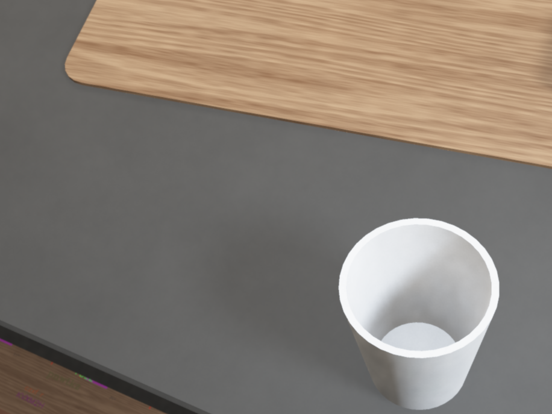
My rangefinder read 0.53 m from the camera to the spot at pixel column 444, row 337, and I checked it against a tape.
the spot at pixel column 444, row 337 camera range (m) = 0.53
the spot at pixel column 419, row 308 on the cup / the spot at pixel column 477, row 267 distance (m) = 0.06
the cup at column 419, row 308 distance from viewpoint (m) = 0.527
